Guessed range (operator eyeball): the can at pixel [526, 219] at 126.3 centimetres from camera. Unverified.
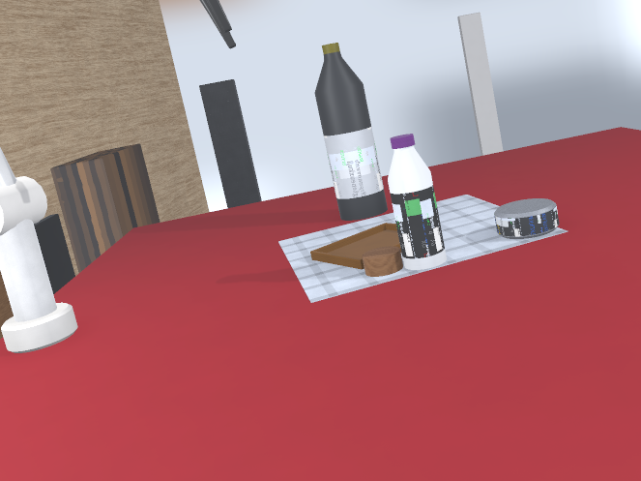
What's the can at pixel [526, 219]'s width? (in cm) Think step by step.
Distance from the camera ≈ 91.6 cm
Opposite edges: (496, 223), (557, 213)
Size in pixels = √((557 - 496)² + (223 - 213)²) = 62 px
Focal length ≈ 690 px
True size = distance from the camera × size in pixels / focal length = 91.6 × 62 / 690 = 8.2 cm
